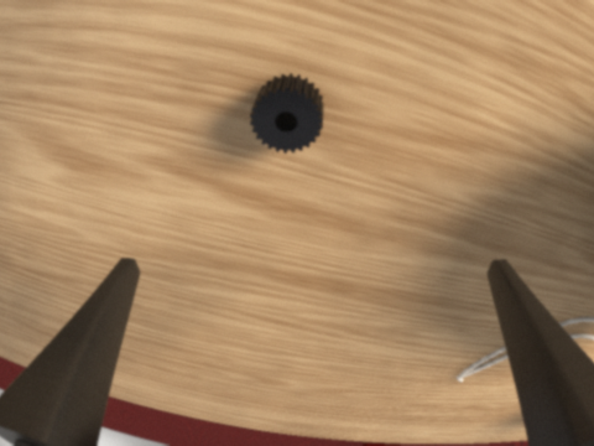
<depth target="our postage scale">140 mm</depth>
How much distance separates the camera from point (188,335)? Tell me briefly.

Measured from the camera, point (188,335) is 259 mm away.

